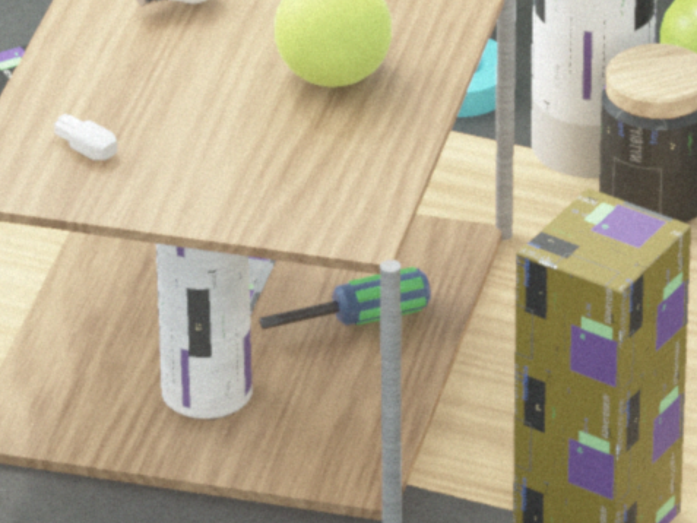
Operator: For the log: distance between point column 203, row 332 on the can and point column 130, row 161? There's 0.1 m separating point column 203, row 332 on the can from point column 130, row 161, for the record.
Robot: Straight line: 0.1 m.
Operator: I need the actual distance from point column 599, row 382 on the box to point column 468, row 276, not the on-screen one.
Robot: 0.3 m
